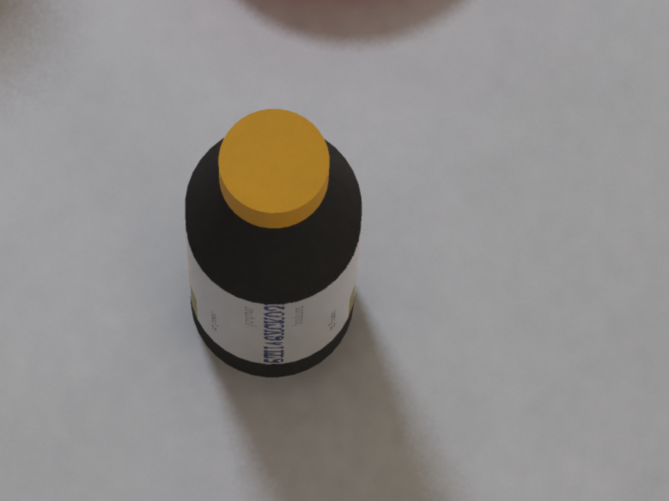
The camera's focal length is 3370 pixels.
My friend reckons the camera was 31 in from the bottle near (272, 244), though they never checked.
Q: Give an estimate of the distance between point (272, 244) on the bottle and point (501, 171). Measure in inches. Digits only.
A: 5.5
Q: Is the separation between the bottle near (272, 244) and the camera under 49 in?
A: yes
